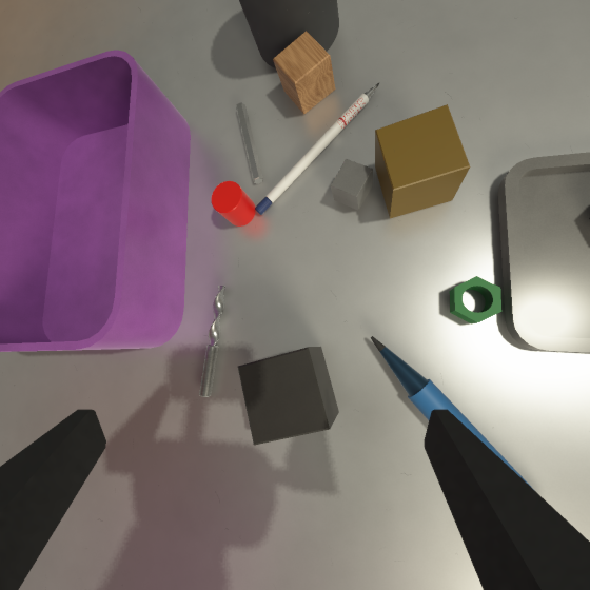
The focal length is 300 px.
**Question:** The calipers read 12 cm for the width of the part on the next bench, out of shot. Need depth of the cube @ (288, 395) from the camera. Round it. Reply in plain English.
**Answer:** 17 cm, roughly.

